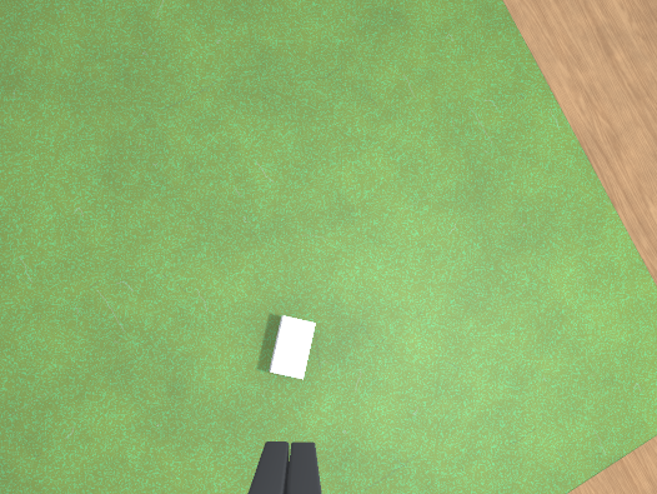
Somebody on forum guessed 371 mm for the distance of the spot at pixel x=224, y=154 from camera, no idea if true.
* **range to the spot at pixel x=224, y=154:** 448 mm.
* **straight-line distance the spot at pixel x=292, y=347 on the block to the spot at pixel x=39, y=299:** 197 mm.
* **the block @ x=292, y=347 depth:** 414 mm.
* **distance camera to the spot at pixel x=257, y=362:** 427 mm.
